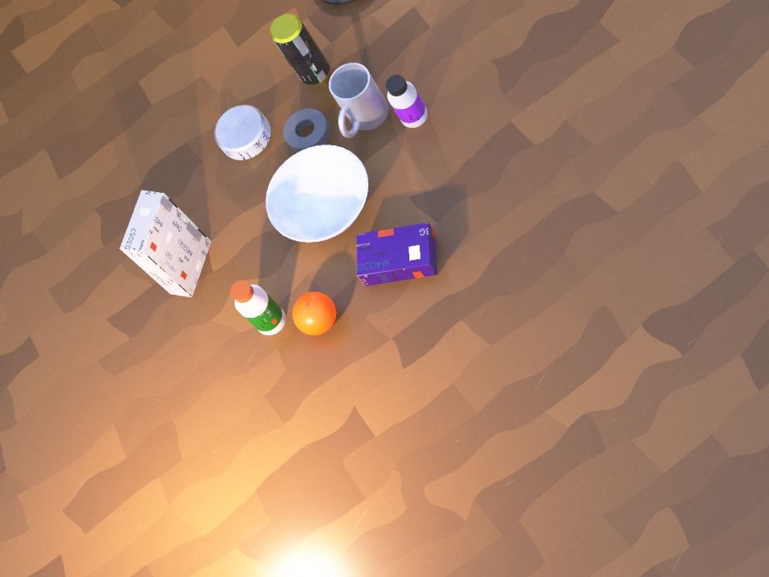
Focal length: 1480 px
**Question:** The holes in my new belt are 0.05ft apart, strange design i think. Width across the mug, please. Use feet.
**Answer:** 0.2

